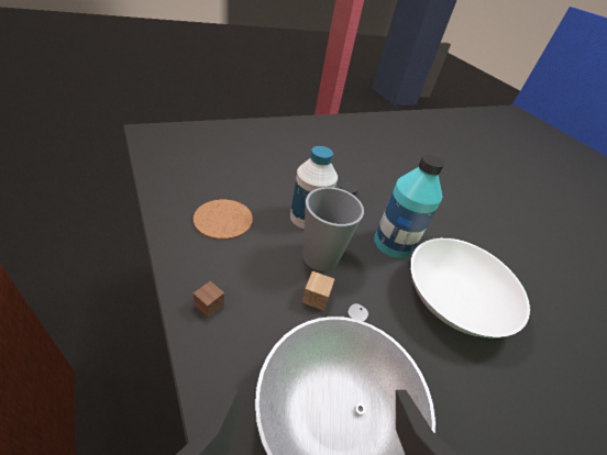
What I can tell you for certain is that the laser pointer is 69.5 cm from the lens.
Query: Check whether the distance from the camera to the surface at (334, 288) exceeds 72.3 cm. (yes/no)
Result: no
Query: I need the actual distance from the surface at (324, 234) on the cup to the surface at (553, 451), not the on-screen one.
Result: 33.4 cm
